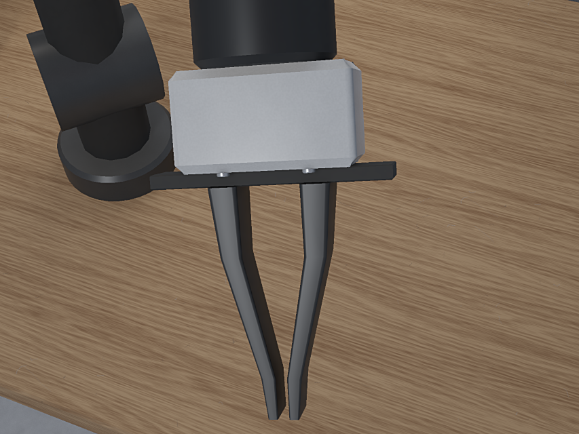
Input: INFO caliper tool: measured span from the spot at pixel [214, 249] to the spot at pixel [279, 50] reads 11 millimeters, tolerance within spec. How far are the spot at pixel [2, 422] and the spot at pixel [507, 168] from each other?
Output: 918 millimeters
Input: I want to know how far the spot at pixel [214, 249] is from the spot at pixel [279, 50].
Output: That 11 millimeters doesn't fit this picture. I'd estimate 443 millimeters.
